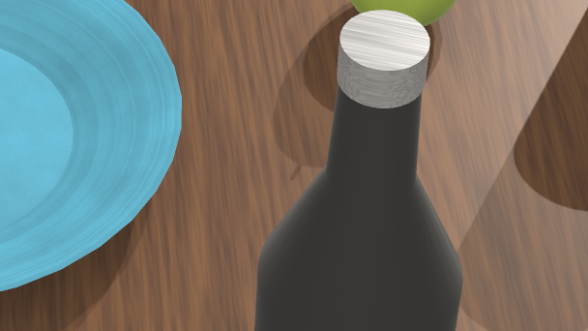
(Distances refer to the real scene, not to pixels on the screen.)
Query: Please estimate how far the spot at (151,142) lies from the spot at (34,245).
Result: Approx. 8.4 cm
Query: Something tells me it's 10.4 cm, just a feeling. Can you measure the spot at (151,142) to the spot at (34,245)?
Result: Approx. 8.4 cm
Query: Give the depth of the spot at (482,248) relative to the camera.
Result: Approx. 108.4 cm
